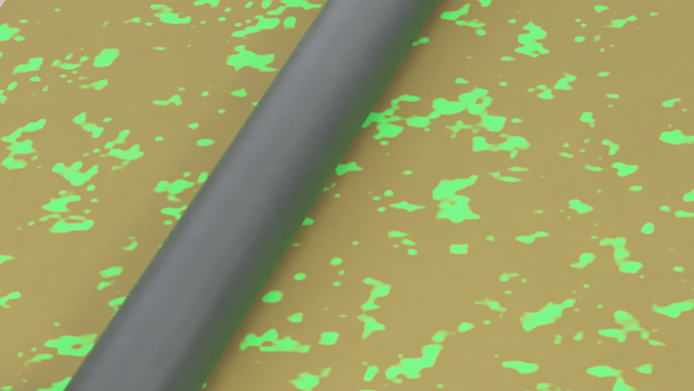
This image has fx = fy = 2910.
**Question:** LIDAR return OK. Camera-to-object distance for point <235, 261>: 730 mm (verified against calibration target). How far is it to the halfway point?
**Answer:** That would be 365 mm.

